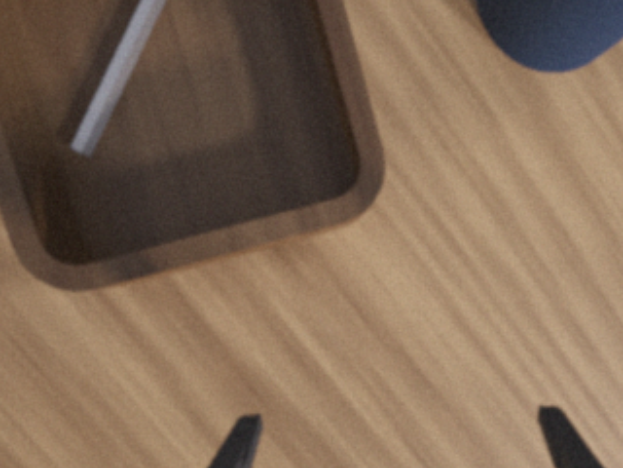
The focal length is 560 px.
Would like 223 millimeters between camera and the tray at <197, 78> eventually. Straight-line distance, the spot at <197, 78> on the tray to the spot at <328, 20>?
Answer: about 48 millimeters
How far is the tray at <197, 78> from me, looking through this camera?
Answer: about 185 millimeters
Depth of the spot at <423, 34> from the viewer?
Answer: about 187 millimeters
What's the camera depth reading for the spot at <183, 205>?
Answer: about 183 millimeters
